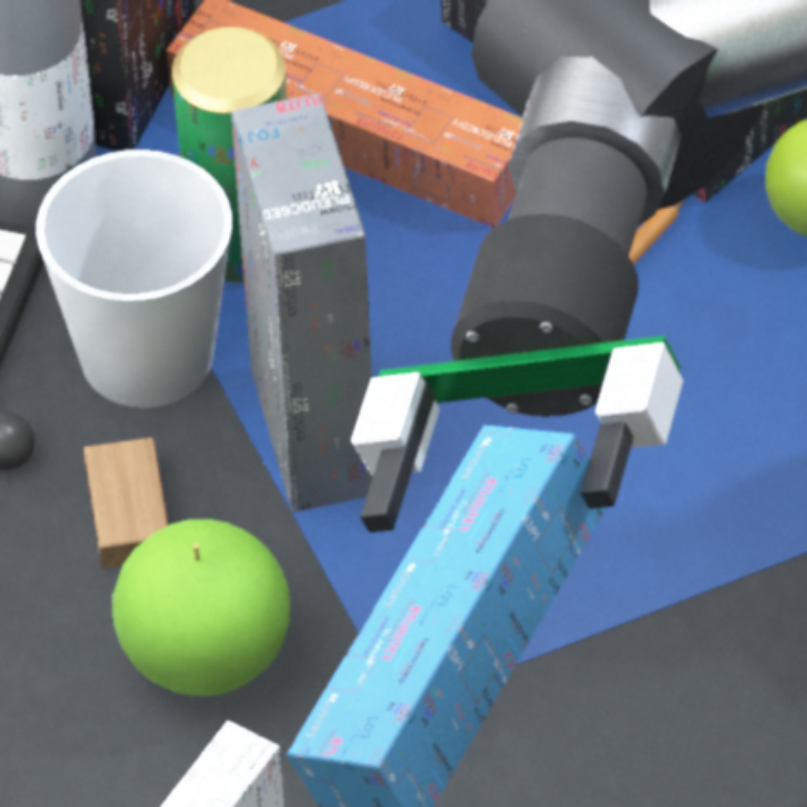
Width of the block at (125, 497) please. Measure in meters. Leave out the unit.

0.03

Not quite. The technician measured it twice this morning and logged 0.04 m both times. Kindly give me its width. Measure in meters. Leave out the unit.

0.04

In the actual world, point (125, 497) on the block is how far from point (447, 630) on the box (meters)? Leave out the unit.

0.53

